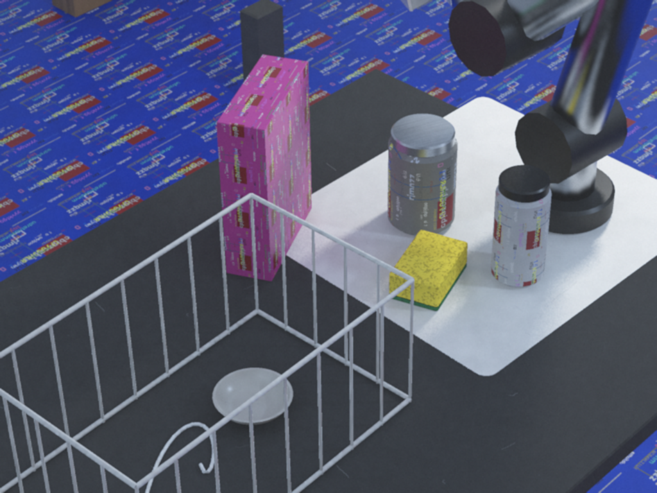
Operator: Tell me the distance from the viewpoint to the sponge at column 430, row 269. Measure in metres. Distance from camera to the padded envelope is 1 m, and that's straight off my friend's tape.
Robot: about 1.9 m
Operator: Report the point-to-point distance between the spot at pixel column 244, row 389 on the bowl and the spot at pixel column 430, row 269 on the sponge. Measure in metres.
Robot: about 0.3 m
